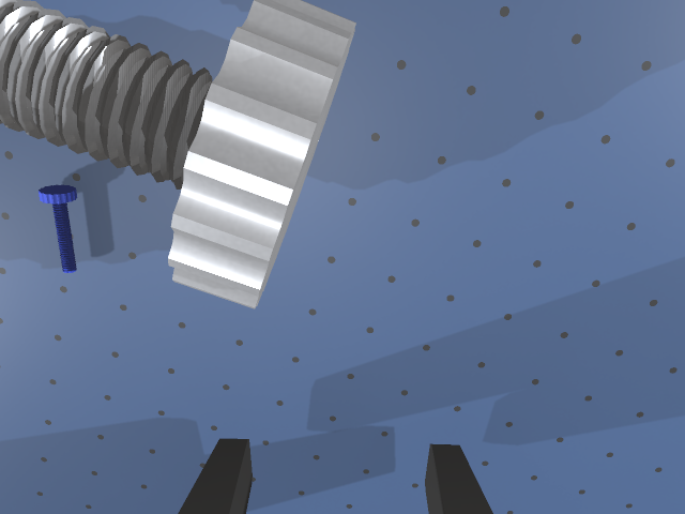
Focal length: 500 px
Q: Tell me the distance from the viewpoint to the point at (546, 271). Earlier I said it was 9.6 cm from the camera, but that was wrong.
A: 11.5 cm.
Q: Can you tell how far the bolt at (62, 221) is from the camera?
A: 11 cm.
